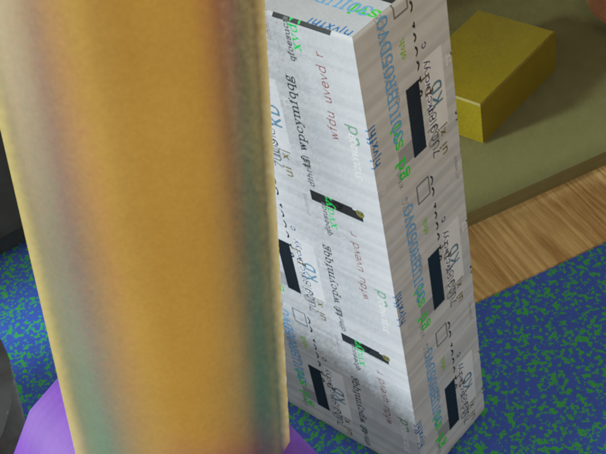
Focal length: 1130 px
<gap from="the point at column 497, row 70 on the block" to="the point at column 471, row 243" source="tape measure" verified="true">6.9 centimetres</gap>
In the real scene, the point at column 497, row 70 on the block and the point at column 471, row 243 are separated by 6.9 centimetres, point to point.
